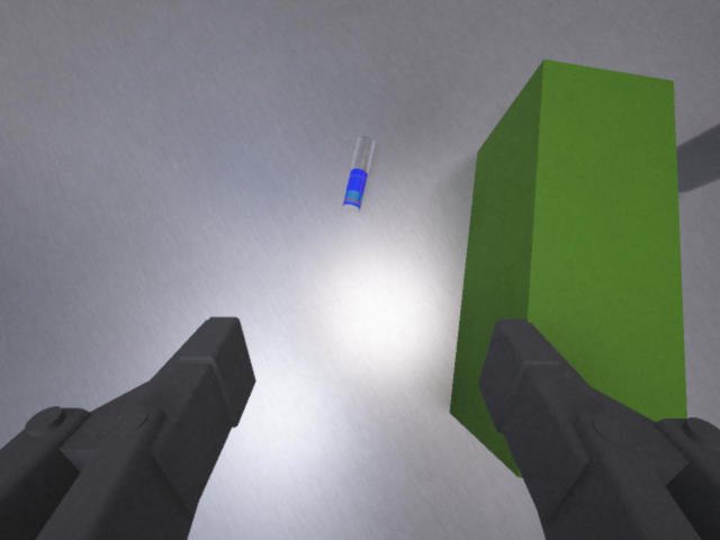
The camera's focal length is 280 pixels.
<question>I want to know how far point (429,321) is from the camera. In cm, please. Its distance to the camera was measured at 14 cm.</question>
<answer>14 cm</answer>
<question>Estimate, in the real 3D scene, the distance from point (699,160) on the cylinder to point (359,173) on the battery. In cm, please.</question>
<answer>about 16.7 cm</answer>
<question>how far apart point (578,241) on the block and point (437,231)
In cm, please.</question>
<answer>about 6.7 cm</answer>
